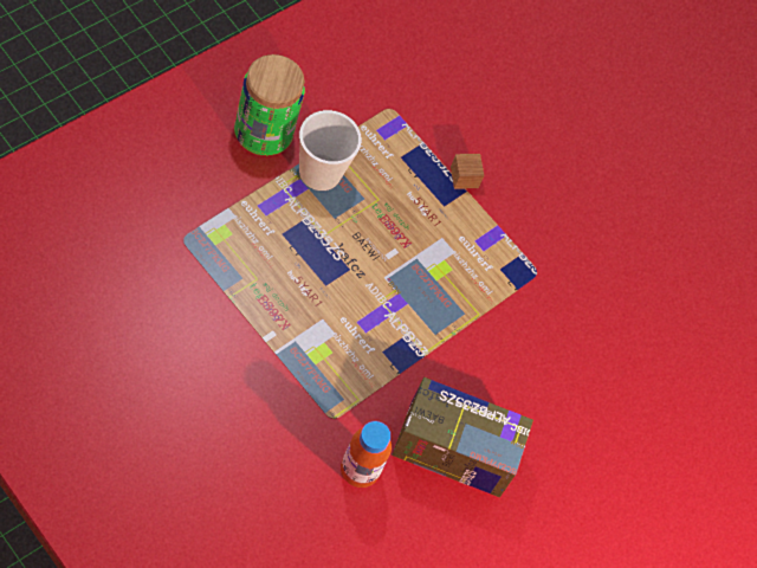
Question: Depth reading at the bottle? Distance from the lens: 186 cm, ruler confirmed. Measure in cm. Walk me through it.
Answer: Distance from the camera = 186.0 cm (your figure)
There's nothing to calculate: the depth is 186.0 cm.
